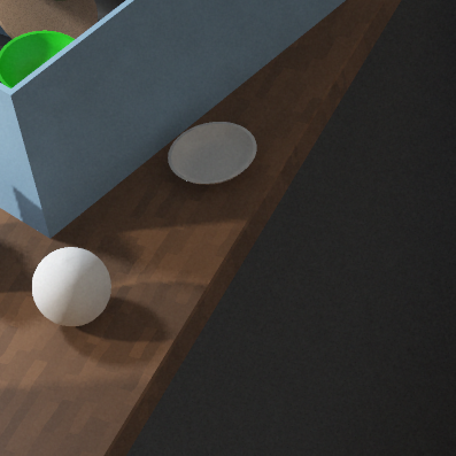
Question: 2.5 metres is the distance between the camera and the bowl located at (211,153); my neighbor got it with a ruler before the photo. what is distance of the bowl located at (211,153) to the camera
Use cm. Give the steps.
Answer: Depth = 250.0 cm (your figure)
So the depth is 250.0 cm.
